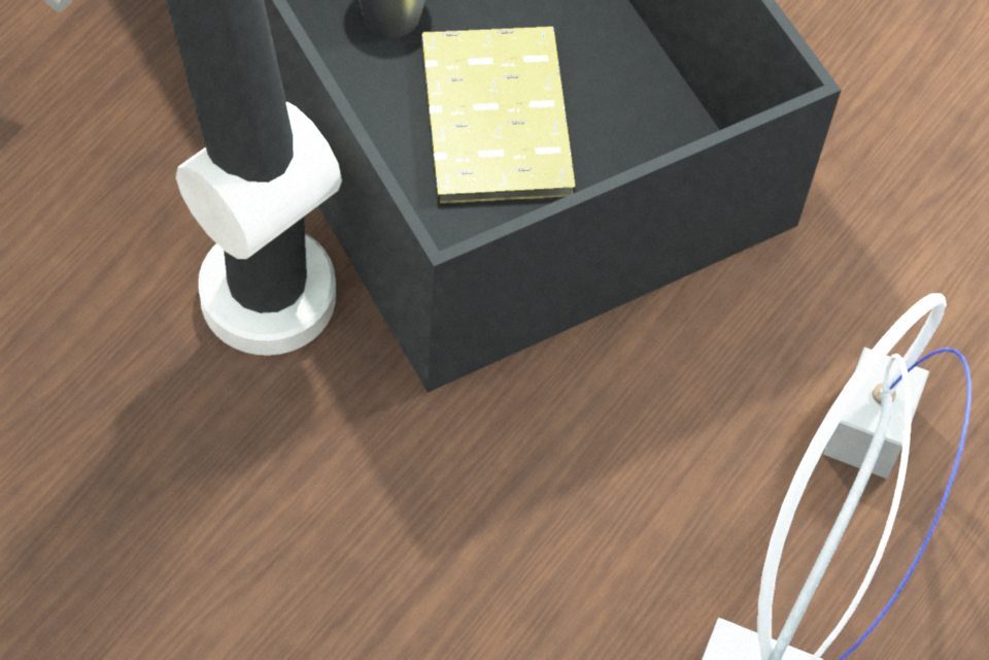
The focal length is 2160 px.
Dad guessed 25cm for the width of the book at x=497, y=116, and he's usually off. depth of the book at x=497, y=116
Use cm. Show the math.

Physical size ≈ 13.2 cm
Edge pixels: (429, 121), (563, 108)
Size in pixels = √((563 − 429)² + (121 − 108)²) = 135 px
Depth = focal length × physical size ÷ size in pixels = 2160 × 13.2 ÷ 135 = 211.2 cm
